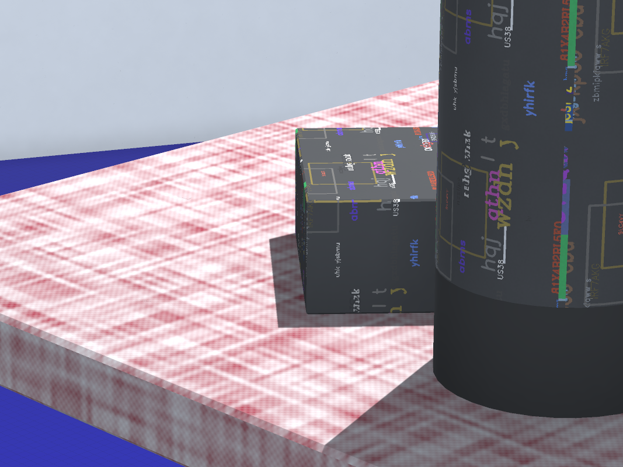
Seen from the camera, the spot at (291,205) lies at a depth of 105.3 centimetres.
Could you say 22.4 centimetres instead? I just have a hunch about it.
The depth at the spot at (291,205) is 105.3 centimetres.
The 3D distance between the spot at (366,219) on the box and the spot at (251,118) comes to 248.5 centimetres.
